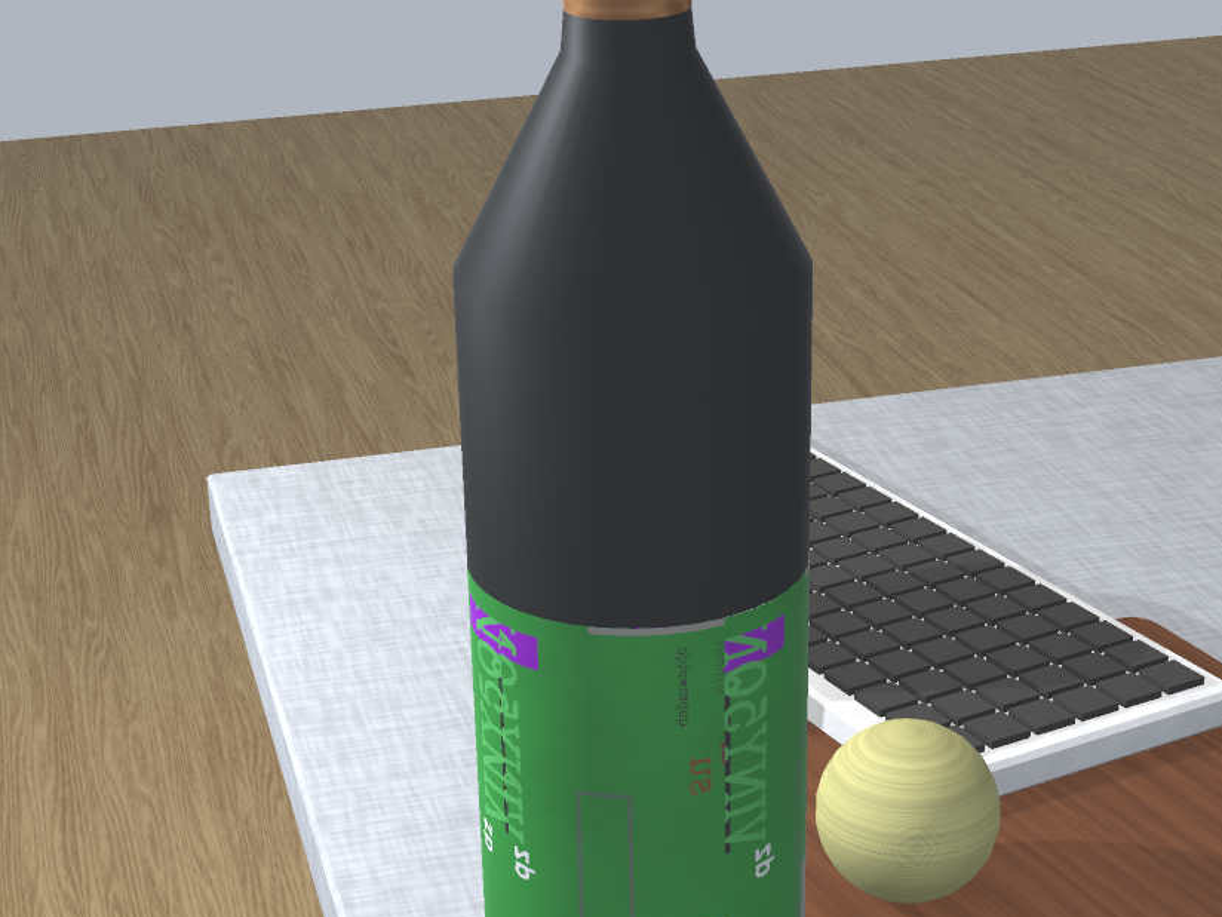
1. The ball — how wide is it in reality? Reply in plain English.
Something like 5.5 cm.
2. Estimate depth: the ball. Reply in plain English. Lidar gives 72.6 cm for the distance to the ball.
The depth is 72.6 cm.
